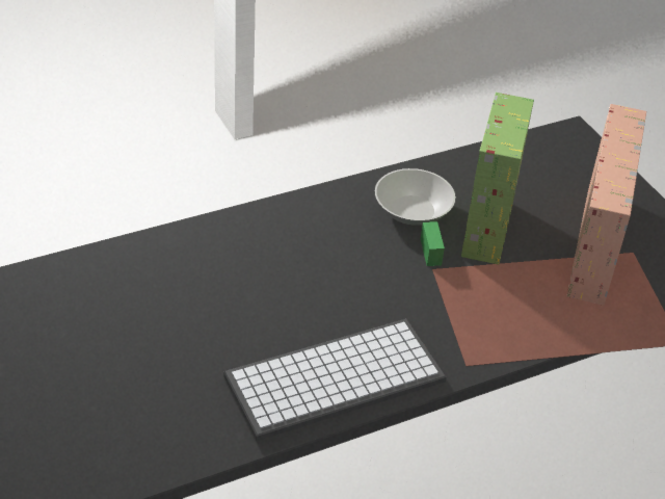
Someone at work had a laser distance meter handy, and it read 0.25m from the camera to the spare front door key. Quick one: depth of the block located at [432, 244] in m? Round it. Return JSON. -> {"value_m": 2}
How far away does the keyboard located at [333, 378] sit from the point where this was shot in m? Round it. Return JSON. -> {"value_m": 1.8}
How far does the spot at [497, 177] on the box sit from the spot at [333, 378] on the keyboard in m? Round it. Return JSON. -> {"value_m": 0.4}
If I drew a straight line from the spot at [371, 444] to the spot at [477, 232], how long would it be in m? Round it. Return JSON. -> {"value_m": 0.8}
